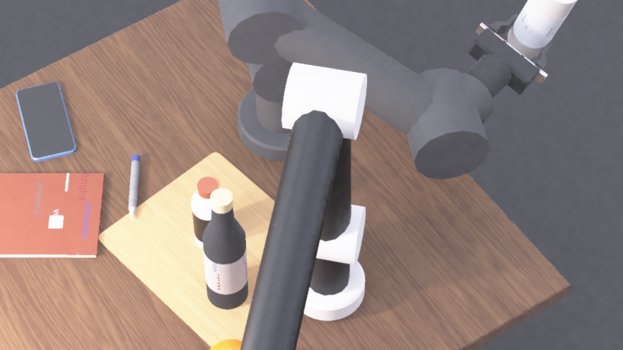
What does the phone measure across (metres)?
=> Around 0.07 metres.
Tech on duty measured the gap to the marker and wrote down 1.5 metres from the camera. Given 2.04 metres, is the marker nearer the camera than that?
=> Yes.
